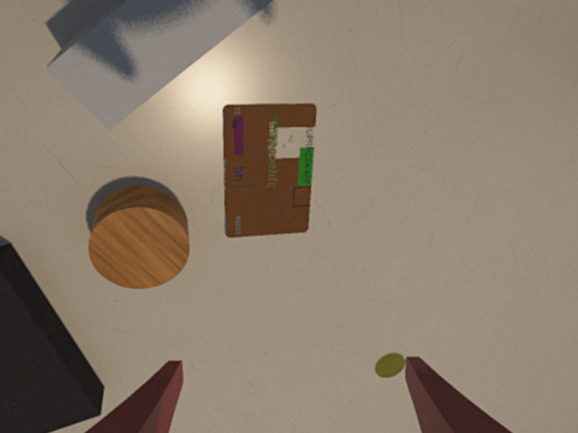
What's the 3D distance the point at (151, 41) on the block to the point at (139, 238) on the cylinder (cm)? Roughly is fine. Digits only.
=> 11
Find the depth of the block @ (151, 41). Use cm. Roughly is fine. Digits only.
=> 23
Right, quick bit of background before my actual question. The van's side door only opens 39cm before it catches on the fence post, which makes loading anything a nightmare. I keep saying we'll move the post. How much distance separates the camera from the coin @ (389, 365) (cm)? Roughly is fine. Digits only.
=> 42
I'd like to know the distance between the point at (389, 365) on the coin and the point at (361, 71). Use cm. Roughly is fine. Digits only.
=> 24
